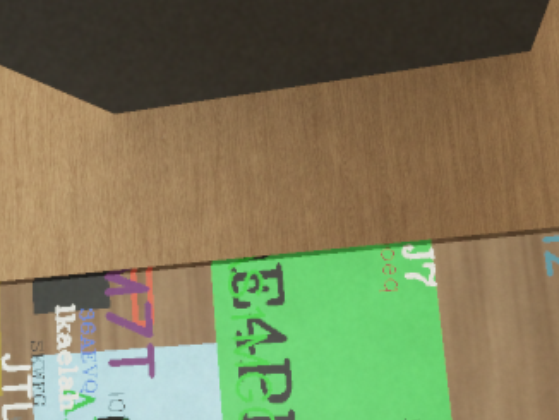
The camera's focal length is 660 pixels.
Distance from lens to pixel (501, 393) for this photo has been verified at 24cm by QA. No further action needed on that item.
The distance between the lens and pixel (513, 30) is 88cm.
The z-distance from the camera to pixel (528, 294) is 24cm.
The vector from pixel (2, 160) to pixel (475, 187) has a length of 82cm.
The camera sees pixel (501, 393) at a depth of 24cm.
